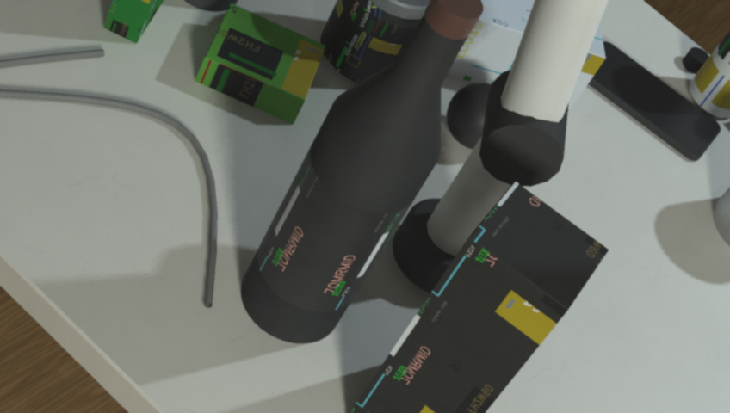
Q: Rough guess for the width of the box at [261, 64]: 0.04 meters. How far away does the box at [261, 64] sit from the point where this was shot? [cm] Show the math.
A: Actual size ≈ 8.5 cm
Edge pixels: (211, 41), (310, 85)
Apparent size = √((310 − 211)² + (85 − 41)²) = 108 px
Focal length ≈ 1430 px
Distance from the camera = focal length × actual size ÷ apparent size = 1430 × 8.5 ÷ 108 = 112.5 cm
